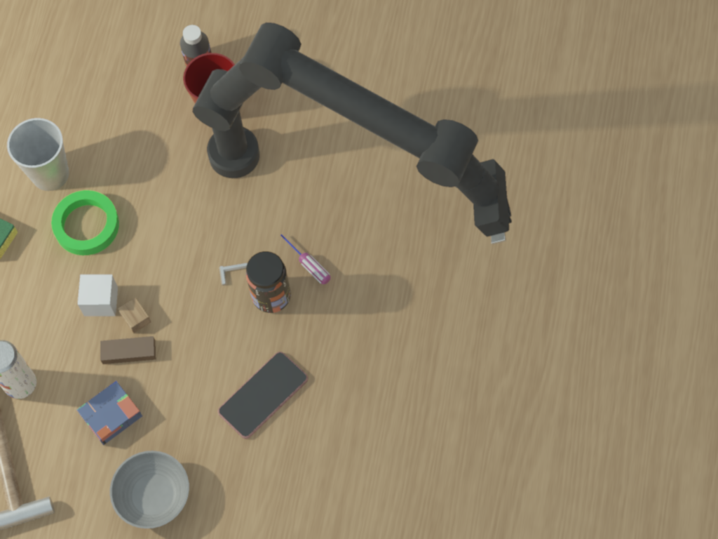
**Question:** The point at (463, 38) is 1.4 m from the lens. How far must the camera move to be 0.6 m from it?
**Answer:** 0.8 m

